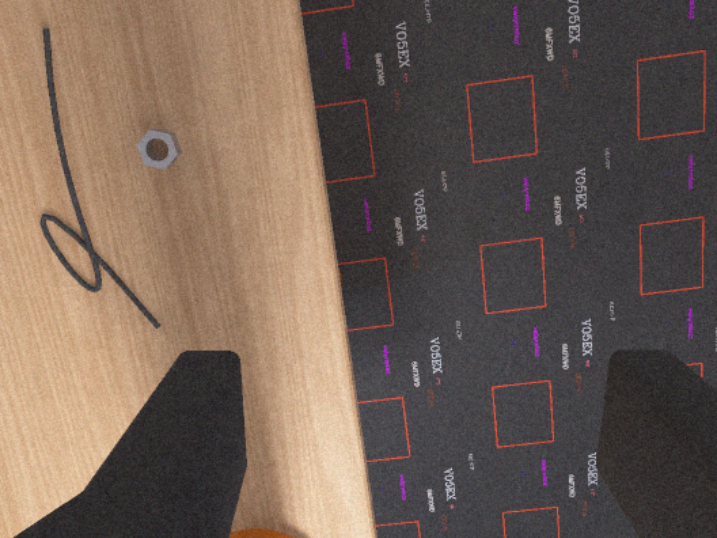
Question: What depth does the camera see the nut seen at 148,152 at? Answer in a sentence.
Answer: The nut seen at 148,152 has a depth from the camera of 33.2 centimeters.

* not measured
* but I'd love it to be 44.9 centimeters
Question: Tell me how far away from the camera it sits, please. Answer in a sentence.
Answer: Measured from the camera, the nut seen at 148,152 is 33.2 centimeters away.

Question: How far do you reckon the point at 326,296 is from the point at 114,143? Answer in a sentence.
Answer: Between the point at 326,296 and the point at 114,143, the distance is 14.6 centimeters.

